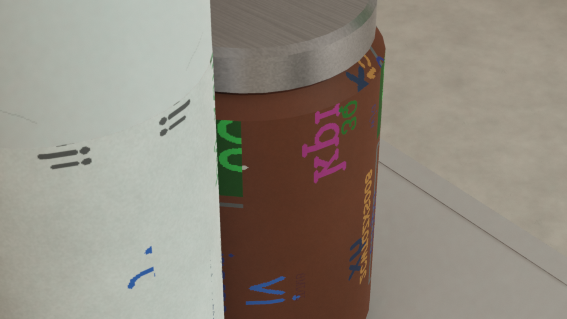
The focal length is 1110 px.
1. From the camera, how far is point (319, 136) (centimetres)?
around 31.5 cm
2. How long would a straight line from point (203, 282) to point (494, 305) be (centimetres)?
around 16.2 cm
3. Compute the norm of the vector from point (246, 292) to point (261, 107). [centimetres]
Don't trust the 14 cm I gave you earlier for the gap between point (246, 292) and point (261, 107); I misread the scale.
around 6.7 cm
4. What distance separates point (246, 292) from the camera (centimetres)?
around 34.3 cm
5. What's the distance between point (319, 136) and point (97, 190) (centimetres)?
around 9.6 cm
